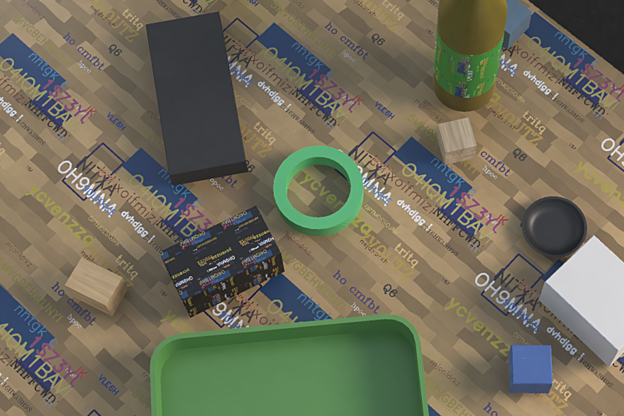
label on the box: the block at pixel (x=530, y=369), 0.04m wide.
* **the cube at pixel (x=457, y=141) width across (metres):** 0.04
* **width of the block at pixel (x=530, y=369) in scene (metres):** 0.04
